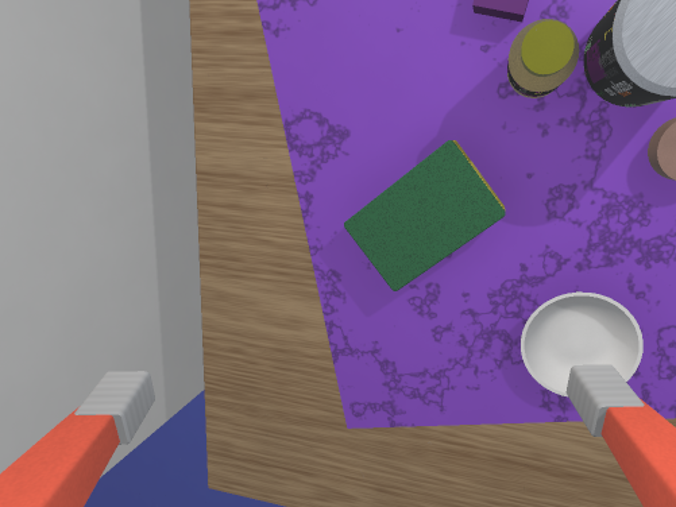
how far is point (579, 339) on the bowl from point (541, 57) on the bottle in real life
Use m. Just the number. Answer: 0.24
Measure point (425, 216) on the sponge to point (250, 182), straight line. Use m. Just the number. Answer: 0.18
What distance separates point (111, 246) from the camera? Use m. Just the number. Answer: 0.59
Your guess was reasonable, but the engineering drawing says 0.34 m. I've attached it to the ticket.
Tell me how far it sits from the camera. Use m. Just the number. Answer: 0.34
